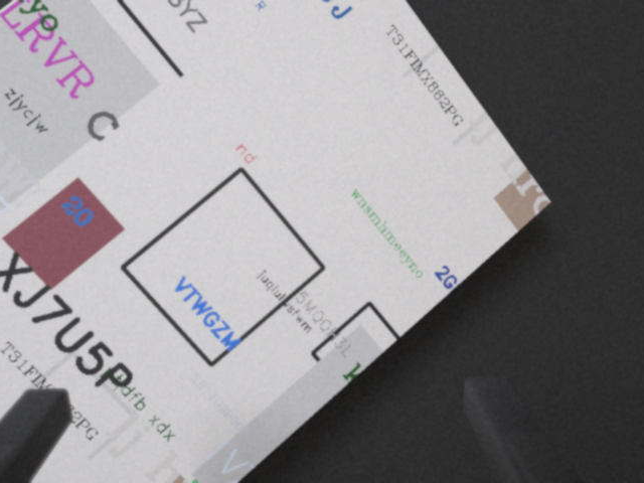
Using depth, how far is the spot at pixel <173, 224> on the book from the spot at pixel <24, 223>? 40 millimeters
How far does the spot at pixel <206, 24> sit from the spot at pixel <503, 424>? 131 millimeters
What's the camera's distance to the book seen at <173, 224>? 164 millimeters
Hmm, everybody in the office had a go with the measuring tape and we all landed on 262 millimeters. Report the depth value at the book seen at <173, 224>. 262 millimeters
